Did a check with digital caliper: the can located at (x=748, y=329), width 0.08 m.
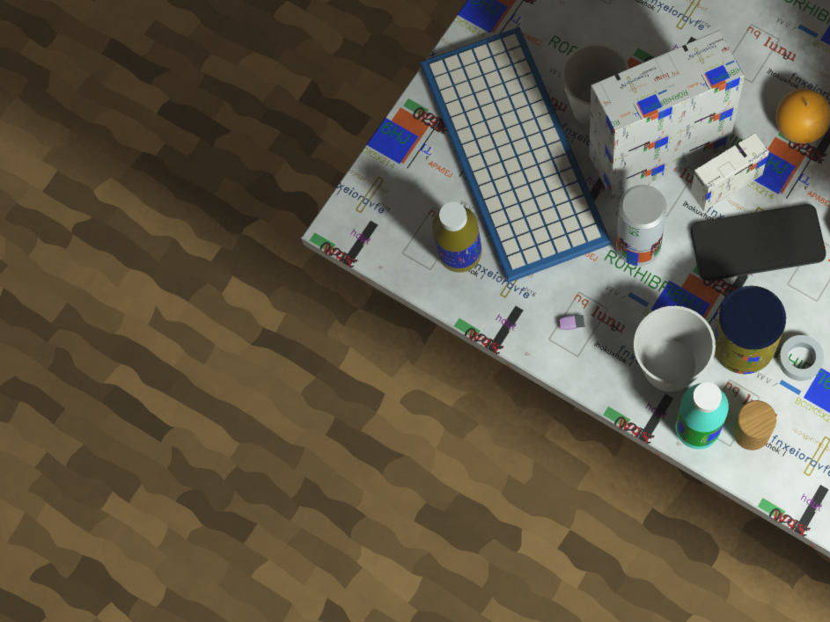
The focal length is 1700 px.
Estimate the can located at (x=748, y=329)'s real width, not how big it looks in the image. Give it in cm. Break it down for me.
True size = 8.0 cm, as given
There's nothing to calculate: the width is 8.0 cm.
